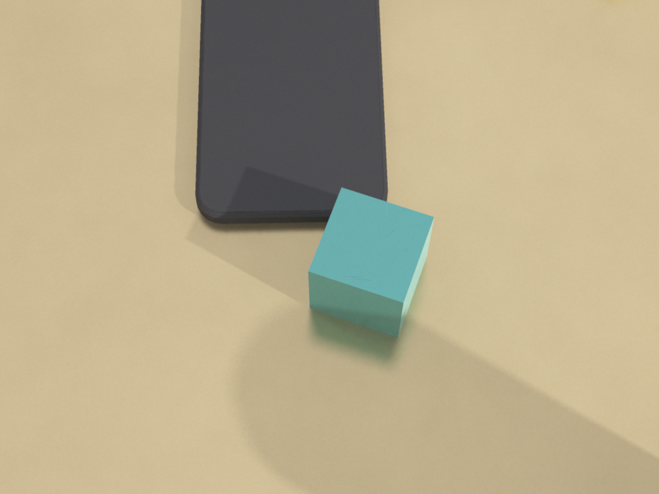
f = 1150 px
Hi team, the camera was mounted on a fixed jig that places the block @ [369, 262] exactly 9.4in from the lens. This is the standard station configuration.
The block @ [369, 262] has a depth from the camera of 9.4in.
